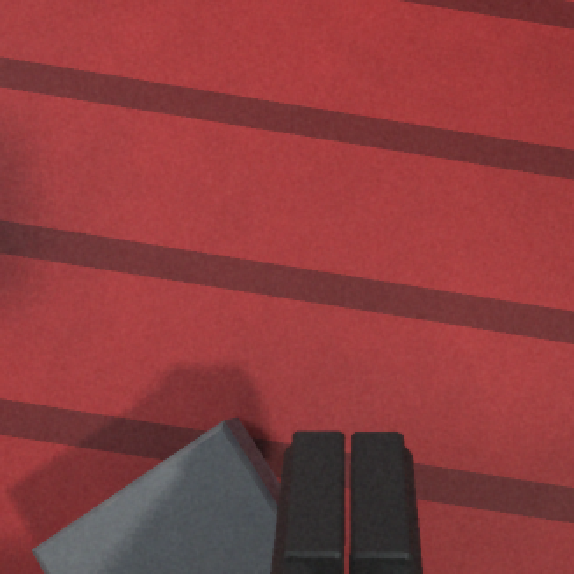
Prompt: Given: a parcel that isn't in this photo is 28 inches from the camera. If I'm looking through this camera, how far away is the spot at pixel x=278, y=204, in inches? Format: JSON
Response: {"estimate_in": 8}

